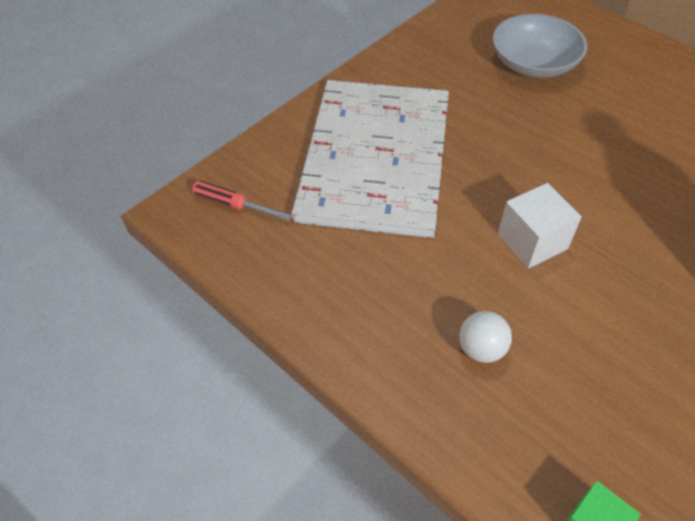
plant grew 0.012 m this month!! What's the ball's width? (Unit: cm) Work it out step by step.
Depth ≈ 50.0 cm
Opposite edges: (459, 337), (510, 337)
Size in pixels = 510 - 459 = 51 px
Focal length ≈ 650 px
Real size = depth * size in pixels / focal length = 50.0 * 51 / 650 = 3.9 cm
